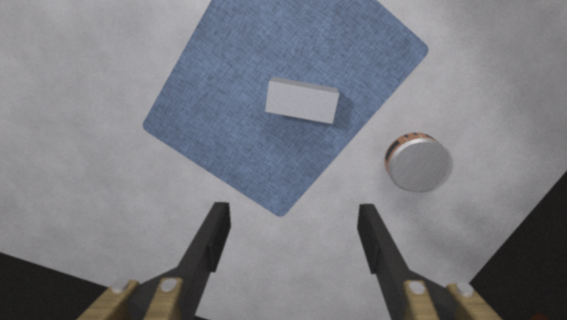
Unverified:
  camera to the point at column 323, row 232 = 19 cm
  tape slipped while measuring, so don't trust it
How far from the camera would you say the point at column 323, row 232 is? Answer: about 50.3 cm
